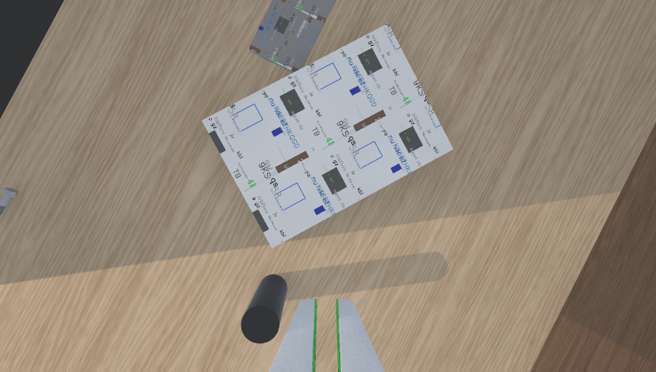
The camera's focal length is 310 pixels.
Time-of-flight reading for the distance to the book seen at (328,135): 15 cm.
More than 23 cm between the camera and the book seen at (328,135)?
No

